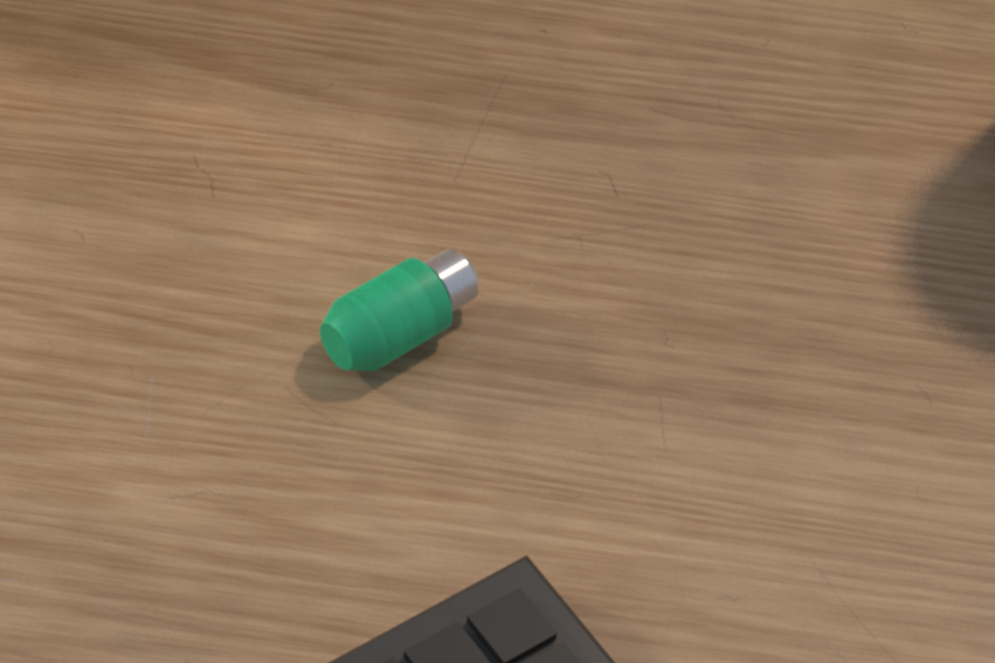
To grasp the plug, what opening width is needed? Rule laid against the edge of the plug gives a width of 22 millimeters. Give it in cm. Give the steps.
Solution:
Real size ≈ 2.2 cm (your figure)
No estimate is needed, so the answer is 2.2 cm.
